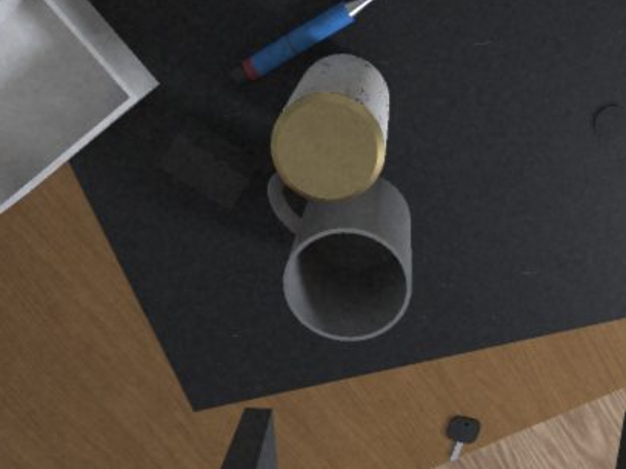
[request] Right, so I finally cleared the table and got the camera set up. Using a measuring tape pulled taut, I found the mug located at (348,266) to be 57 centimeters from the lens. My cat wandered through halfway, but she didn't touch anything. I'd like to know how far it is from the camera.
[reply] 57 centimeters.
